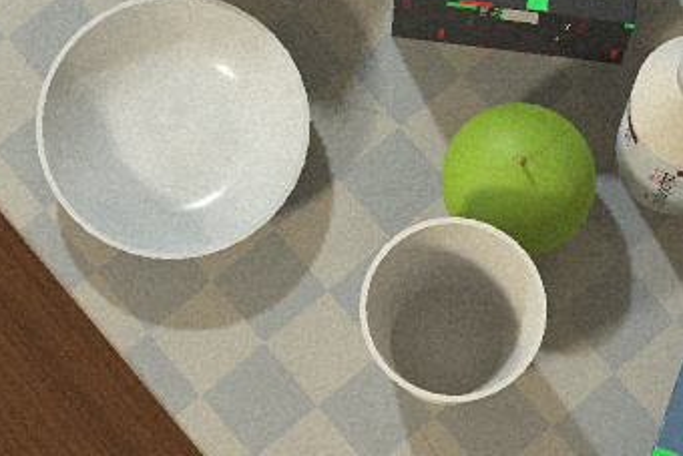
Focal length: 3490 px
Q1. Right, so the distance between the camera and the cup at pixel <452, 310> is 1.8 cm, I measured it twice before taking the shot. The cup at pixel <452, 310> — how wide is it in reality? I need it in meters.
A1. 0.09 m.

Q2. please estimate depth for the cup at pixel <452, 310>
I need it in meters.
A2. 1.8 cm can't be right. It looks like about 1.76 m.

